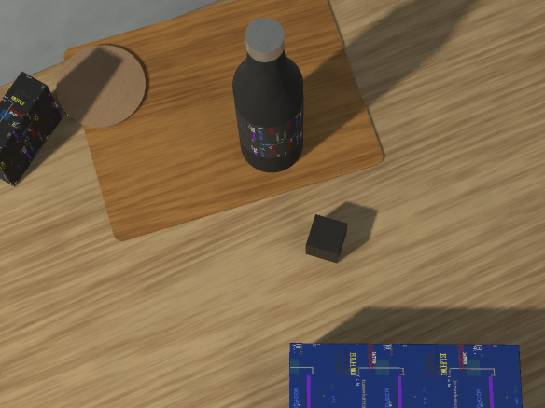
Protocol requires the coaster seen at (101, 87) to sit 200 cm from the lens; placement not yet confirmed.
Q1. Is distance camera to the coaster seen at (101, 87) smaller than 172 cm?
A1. yes

